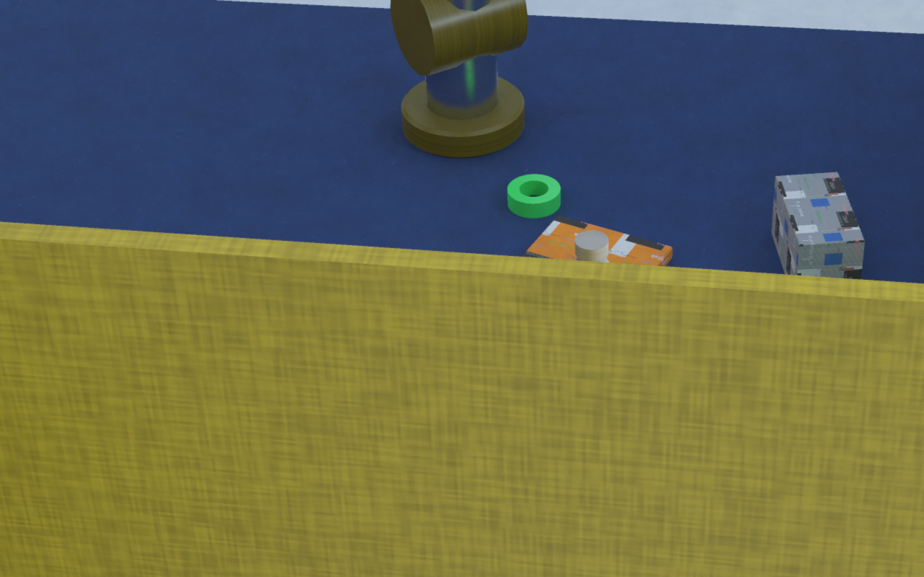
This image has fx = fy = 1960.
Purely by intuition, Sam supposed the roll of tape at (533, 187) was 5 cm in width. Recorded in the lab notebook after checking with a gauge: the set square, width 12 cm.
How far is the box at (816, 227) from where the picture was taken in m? 1.96 m
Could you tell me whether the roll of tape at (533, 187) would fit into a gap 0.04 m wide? No
